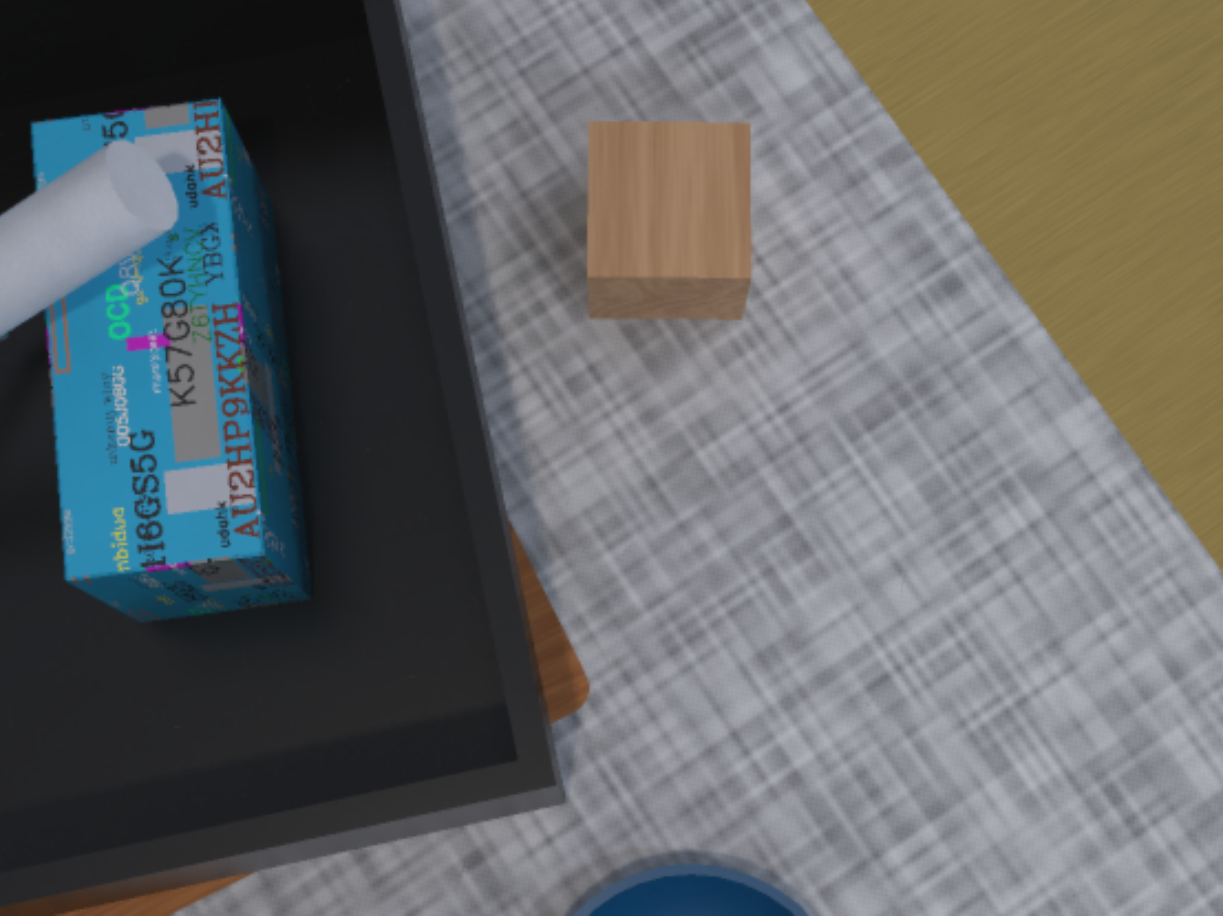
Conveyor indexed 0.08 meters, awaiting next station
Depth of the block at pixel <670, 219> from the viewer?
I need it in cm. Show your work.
True size ~ 4.7 cm
Opposite edges: (588, 220), (749, 220)
Size in pixels = 749 - 588 = 161 px
Focal length ~ 2170 px
Distance = focal length * true size / size in pixels = 2170 * 4.7 / 161 = 63.3 cm
